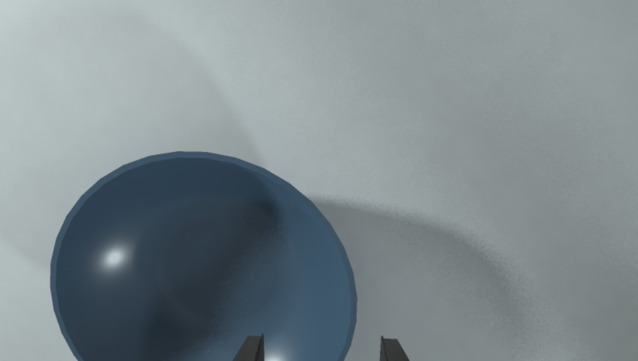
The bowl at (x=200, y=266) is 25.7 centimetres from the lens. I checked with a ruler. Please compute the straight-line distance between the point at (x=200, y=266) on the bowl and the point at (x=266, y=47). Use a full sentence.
Between the point at (x=200, y=266) on the bowl and the point at (x=266, y=47), the distance is 13.1 centimetres.
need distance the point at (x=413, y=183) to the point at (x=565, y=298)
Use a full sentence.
The direct distance between the point at (x=413, y=183) and the point at (x=565, y=298) works out to 11.3 centimetres.
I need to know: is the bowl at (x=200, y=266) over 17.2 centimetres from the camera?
yep
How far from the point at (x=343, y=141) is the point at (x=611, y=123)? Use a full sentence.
The Euclidean distance from the point at (x=611, y=123) to the point at (x=343, y=141) measures 14 centimetres.
